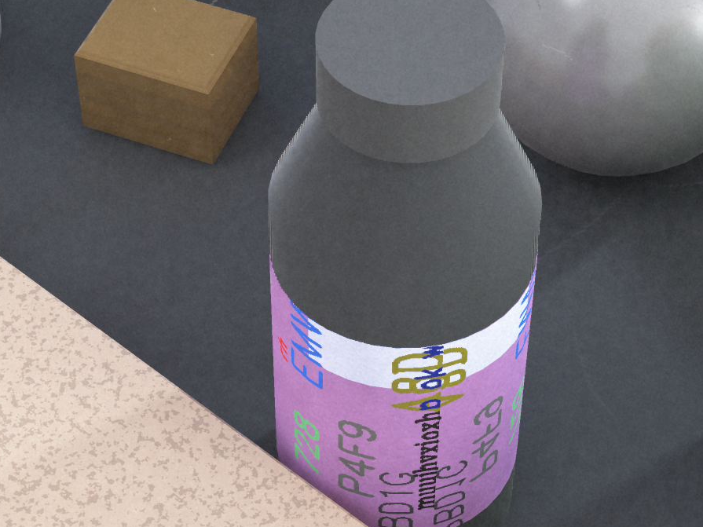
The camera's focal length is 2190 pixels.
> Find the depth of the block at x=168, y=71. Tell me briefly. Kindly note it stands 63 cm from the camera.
63 cm, as you mentioned.
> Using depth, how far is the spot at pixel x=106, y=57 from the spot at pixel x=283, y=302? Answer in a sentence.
I get 16.2 cm.
